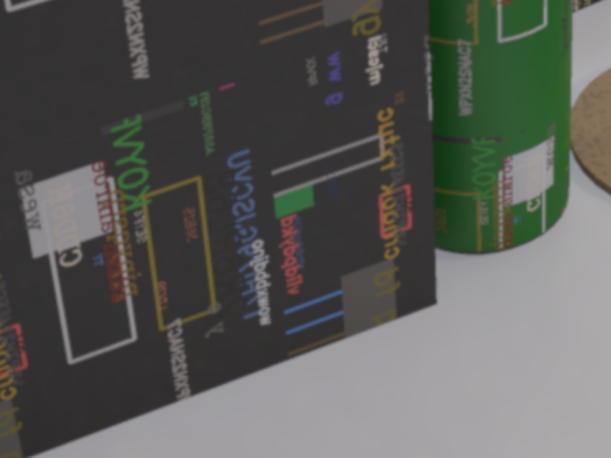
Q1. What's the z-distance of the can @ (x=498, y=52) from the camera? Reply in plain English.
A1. The depth of the can @ (x=498, y=52) is 0.765 m.

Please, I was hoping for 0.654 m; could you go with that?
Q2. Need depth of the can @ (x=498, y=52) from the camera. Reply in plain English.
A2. The can @ (x=498, y=52) sits 0.765 m from the camera.

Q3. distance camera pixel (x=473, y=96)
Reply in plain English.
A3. The camera is separated from pixel (x=473, y=96) by 0.776 m.

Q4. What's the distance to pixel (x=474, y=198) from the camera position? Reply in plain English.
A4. Seen from the camera, pixel (x=474, y=198) lies at a depth of 0.804 m.

